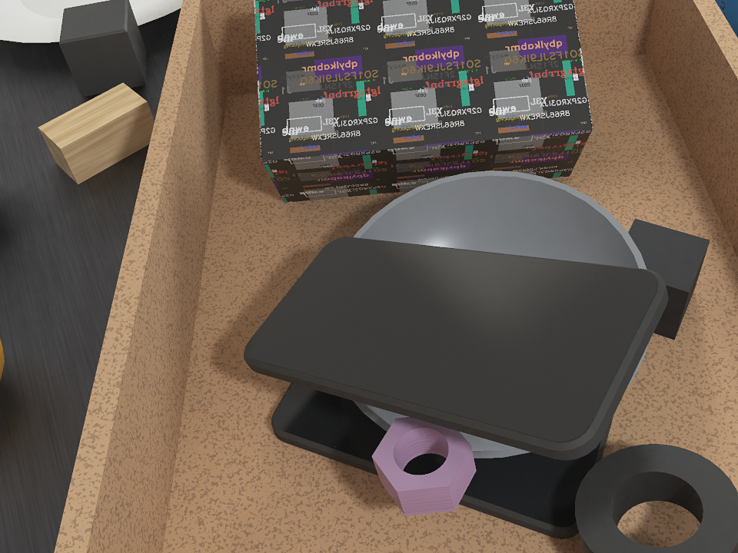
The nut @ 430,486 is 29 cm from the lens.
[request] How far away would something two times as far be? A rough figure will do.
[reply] 58 cm
